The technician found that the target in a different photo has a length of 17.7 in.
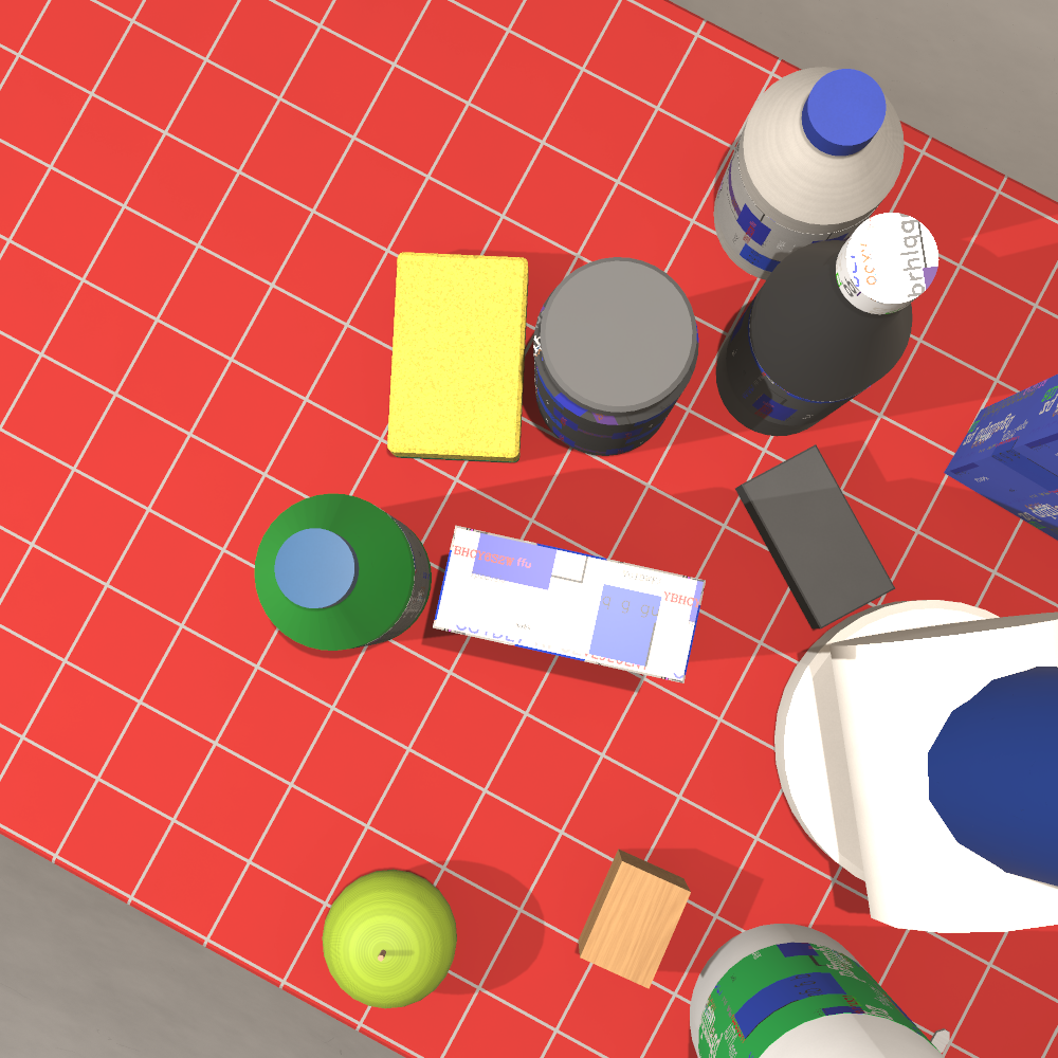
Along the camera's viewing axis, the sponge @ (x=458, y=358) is 26.7 in out.
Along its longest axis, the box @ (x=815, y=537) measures 3 in.
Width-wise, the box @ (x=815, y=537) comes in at 1.7 in.
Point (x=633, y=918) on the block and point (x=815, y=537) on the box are 7.6 in apart.
